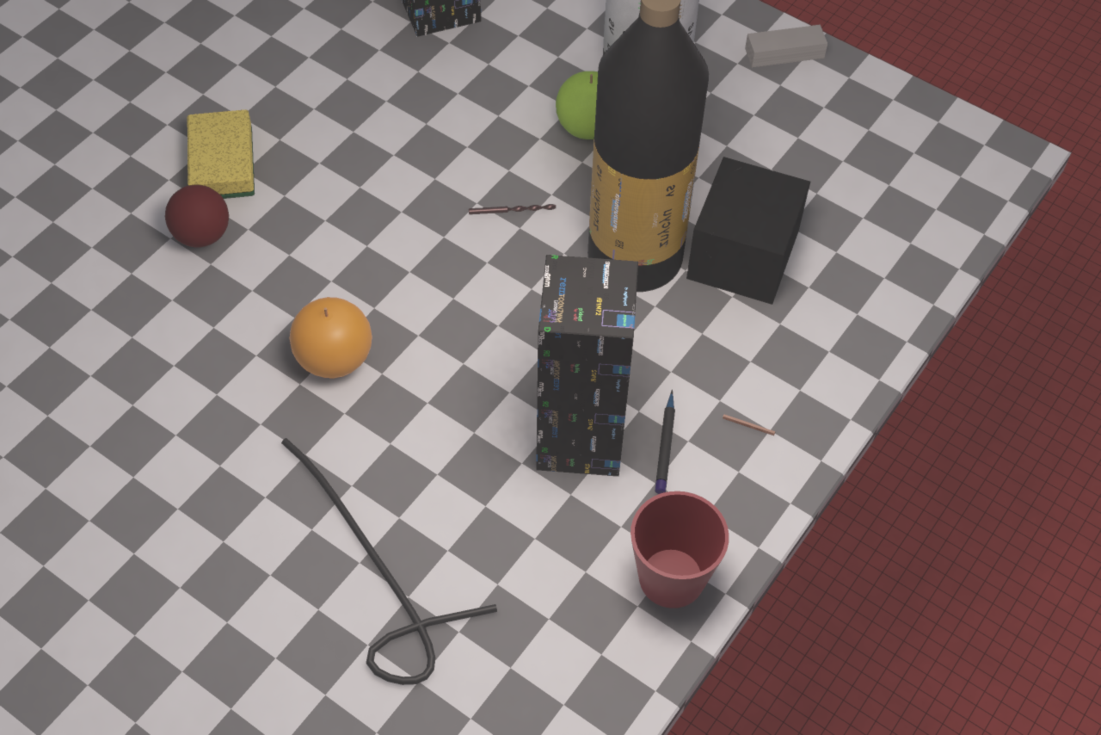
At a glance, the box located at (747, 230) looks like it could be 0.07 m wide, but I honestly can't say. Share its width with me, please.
0.09 m.
